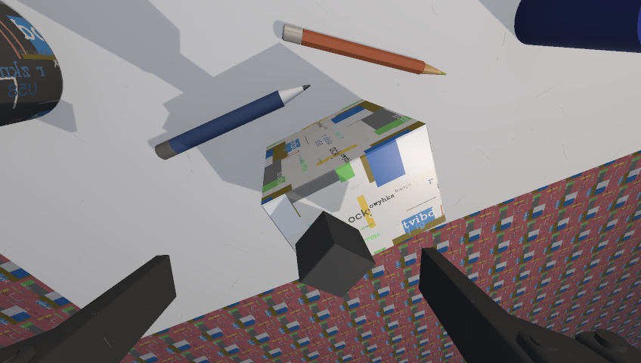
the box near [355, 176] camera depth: 12 cm
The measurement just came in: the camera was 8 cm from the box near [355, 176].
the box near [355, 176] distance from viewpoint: 8 cm
